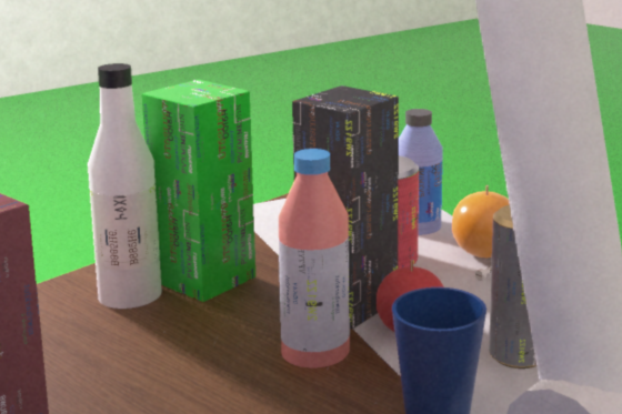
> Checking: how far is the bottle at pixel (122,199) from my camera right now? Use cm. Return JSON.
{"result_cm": 93.2}
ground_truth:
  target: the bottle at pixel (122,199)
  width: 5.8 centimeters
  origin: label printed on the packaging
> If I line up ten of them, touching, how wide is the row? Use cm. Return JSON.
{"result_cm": 58}
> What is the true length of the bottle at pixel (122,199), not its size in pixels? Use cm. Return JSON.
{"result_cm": 23.6}
